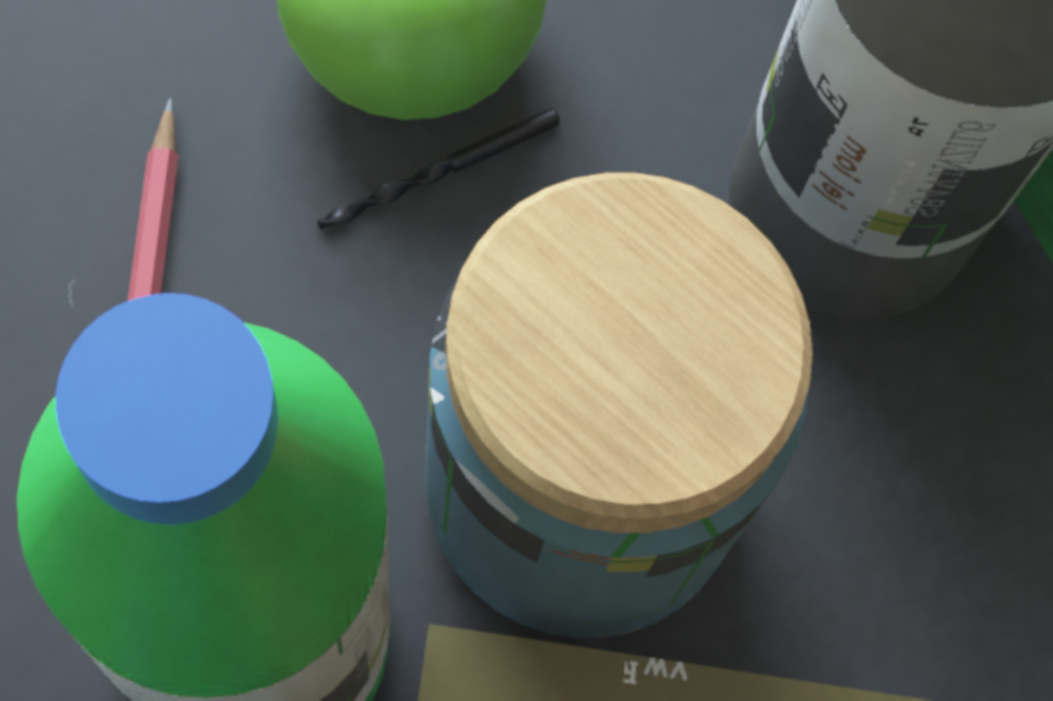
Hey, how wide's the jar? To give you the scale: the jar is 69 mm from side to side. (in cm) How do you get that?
Actual span ≈ 6.9 cm (from the question)
There's nothing to calculate: the width is 6.9 cm.
